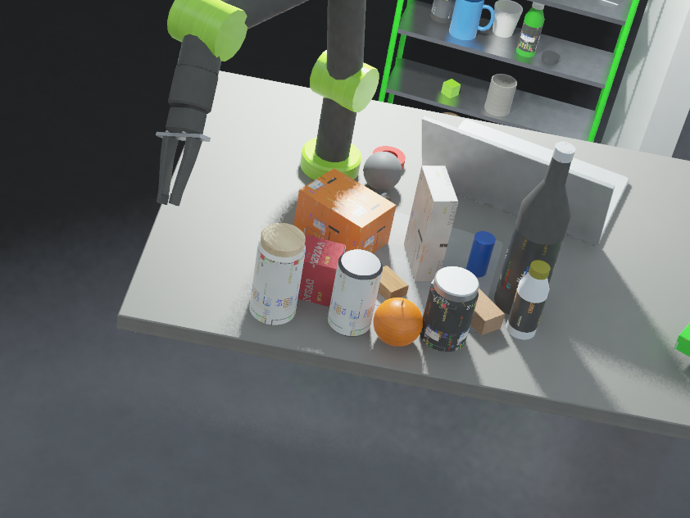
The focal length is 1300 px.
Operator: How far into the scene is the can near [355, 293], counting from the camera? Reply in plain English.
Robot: 1.89 m or so.
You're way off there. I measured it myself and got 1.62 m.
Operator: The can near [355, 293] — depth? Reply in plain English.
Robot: The camera is 1.62 m from the can near [355, 293].
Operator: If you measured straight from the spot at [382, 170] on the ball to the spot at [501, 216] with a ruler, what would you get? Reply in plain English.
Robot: I get 0.19 m.
